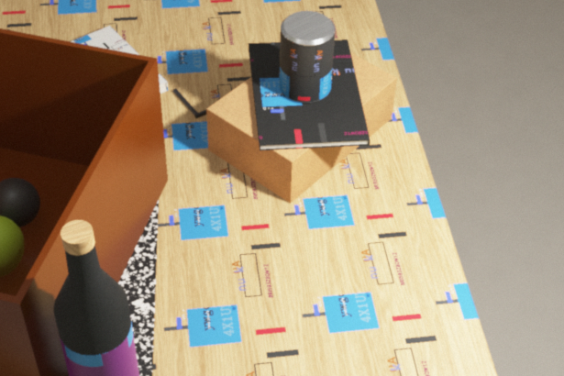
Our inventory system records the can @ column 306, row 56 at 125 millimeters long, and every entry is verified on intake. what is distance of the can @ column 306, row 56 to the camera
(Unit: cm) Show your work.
Physical span = 12.5 cm (as stated)
Opposite edges: (304, 102), (308, 11)
Span in the image = √((308 − 304)² + (102 − 11)²) = 91 px
Focal length ≈ 1000 px
Depth = focal length × physical span ÷ span in the image = 1000 × 12.5 ÷ 91 = 137.4 cm
